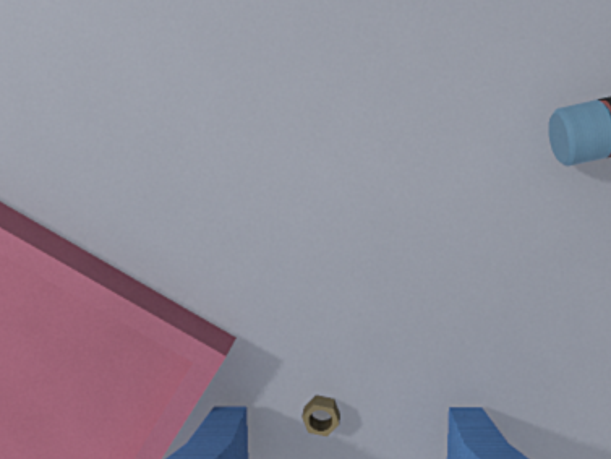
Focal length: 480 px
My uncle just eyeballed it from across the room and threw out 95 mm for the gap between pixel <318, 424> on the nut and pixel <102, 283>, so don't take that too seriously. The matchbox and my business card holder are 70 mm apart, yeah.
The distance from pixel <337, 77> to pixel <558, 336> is 93 mm.
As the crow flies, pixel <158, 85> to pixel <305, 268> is 60 mm.
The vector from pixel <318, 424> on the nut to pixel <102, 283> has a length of 72 mm.
